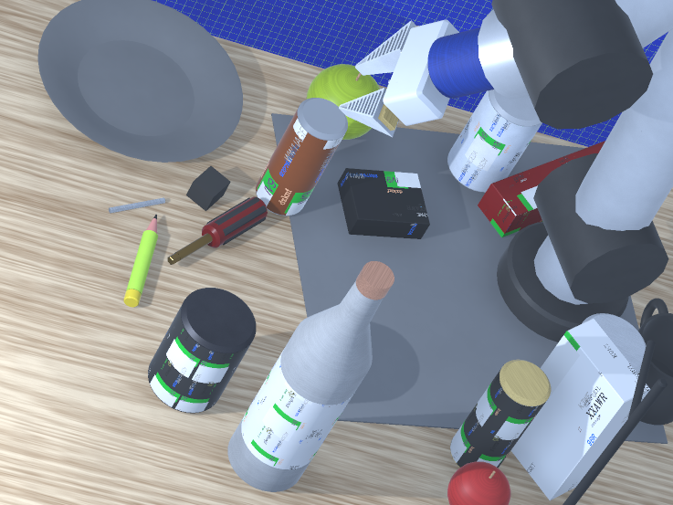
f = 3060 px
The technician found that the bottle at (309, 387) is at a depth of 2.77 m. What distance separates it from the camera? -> 2.77 m
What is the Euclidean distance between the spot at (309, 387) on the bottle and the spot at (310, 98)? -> 0.38 m
